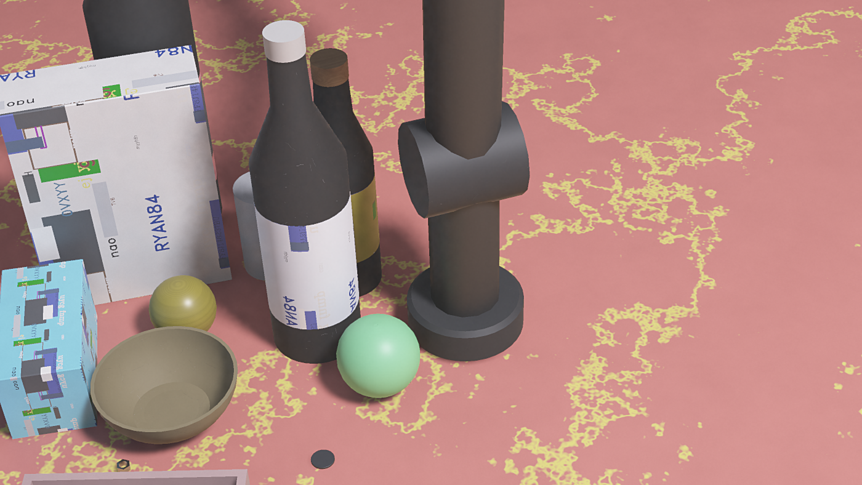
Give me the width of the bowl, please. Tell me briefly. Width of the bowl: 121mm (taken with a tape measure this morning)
121mm wide.
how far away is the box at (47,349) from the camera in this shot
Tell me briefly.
That's 1162mm.
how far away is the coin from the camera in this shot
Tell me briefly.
1152mm from the camera.
